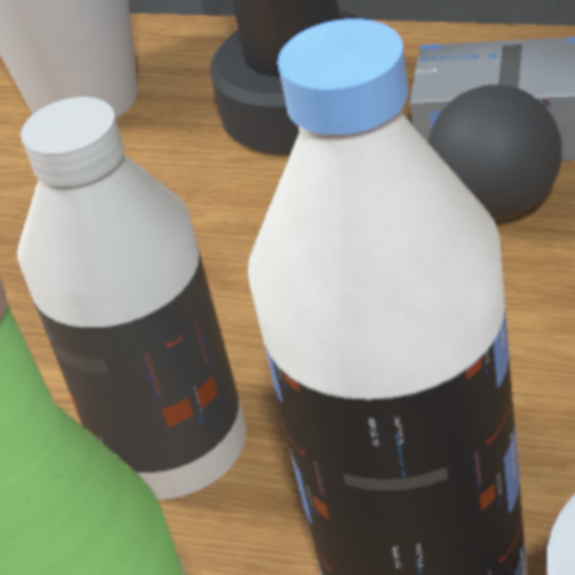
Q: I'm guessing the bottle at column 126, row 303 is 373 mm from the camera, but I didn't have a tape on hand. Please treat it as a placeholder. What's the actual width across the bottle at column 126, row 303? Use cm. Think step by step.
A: Depth ≈ 47.5 cm
Edge pixels: (43, 324), (203, 271)
Apparent size = √((203 - 43)² + (324 - 271)²) = 169 px
Focal length ≈ 1410 px
Actual size = depth · apparent size / focal length = 47.5 · 169 / 1410 = 5.7 cm
